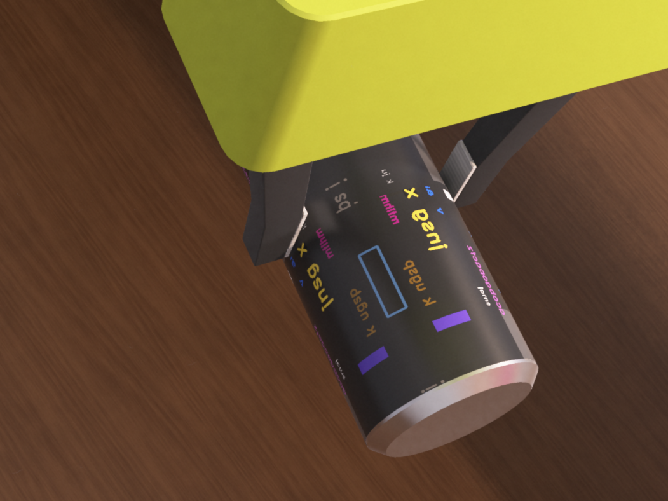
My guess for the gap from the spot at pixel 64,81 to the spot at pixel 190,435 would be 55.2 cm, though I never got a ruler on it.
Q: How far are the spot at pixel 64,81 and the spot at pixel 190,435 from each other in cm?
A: 41.3 cm
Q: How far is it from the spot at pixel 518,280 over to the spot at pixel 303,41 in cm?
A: 126 cm
